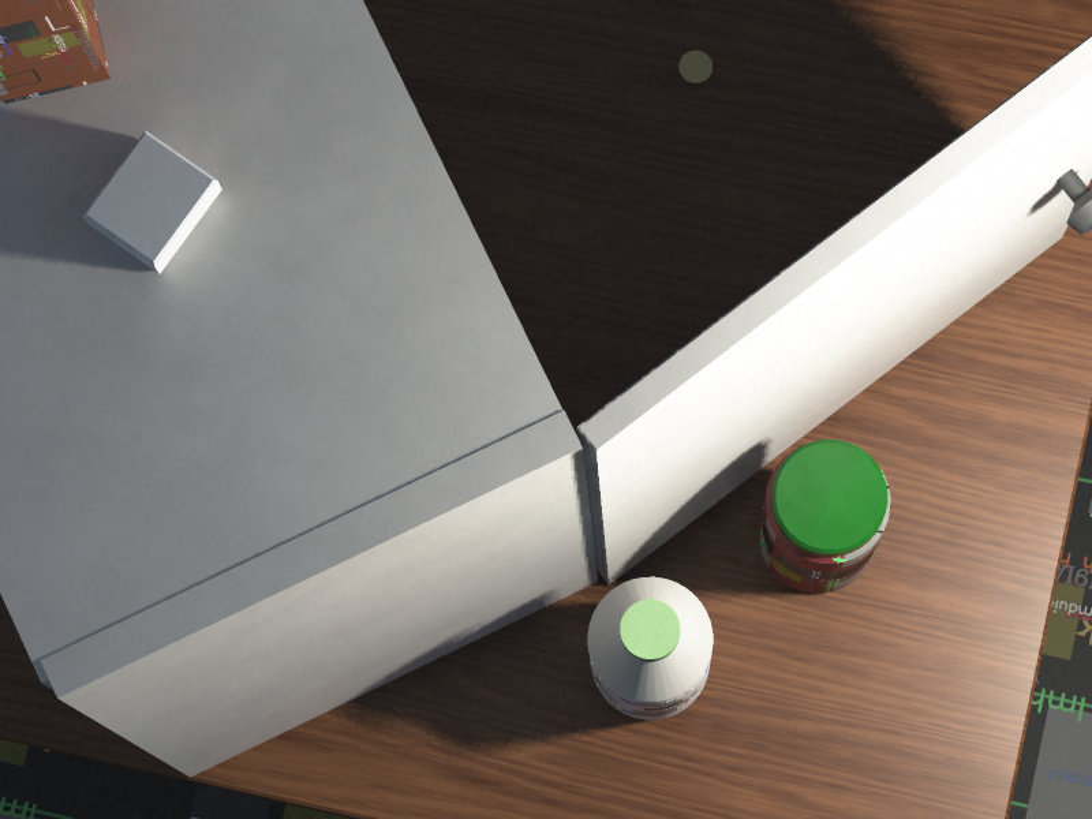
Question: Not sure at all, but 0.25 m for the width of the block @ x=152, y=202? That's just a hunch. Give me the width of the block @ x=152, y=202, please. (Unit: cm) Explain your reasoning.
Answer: Distance from the camera ≈ 162.2 cm
Edge pixels: (114, 174), (191, 230)
Span in the image = √((191 - 114)² + (230 - 174)²) = 95 px
Focal length ≈ 3860 px
True span = distance from the camera × span in the image / focal length = 162.2 × 95 / 3860 = 4.0 cm
